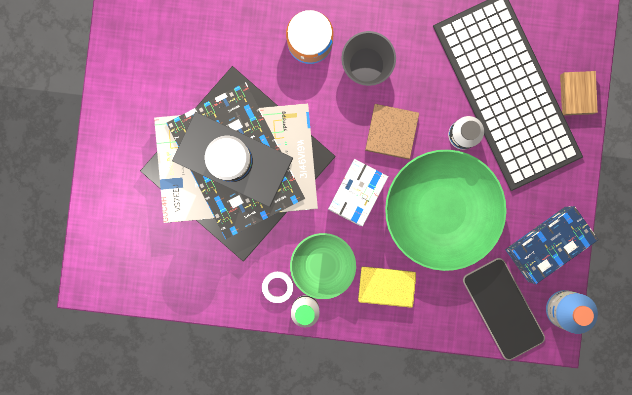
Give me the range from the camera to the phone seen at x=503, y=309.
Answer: 2.15 meters
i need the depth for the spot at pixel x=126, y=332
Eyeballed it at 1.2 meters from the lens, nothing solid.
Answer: 2.96 meters
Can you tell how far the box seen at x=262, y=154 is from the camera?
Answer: 2.06 meters
